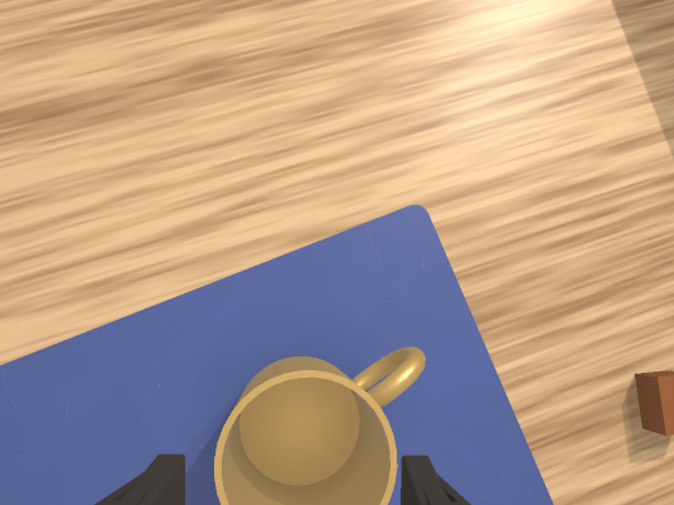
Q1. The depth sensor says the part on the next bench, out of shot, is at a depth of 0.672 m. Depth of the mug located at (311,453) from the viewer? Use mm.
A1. About 286 millimeters.

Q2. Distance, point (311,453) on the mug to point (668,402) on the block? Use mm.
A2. About 221 millimeters.

